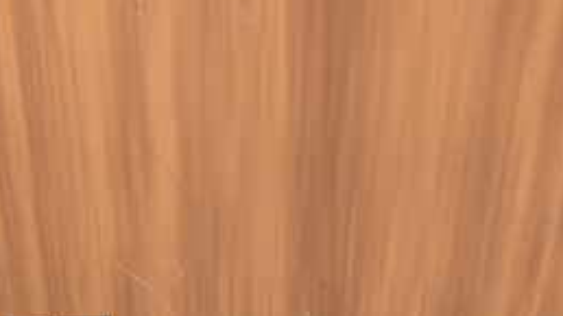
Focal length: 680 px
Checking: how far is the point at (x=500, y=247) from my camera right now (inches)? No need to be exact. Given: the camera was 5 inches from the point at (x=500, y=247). 5
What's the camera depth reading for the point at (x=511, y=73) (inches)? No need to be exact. 4
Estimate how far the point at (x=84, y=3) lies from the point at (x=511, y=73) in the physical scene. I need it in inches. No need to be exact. 3
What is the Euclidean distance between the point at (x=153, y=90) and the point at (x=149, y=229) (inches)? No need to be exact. 1
